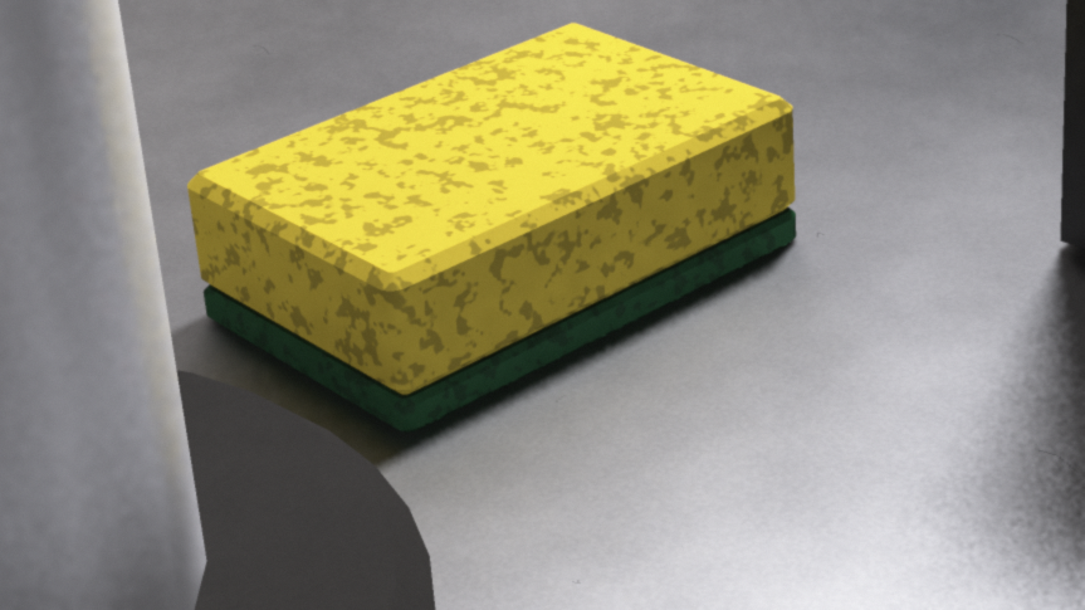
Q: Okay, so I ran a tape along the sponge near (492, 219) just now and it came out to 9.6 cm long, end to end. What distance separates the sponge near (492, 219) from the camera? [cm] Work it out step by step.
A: Physical size = 9.6 cm (from the question)
Endpoints: (232, 330), (792, 108)
Size in pixels = √((792 − 232)² + (330 − 108)²) = 602 px
Focal length ≈ 2340 px
Distance = focal length × physical size ÷ size in pixels = 2340 × 9.6 ÷ 602 = 37.3 cm
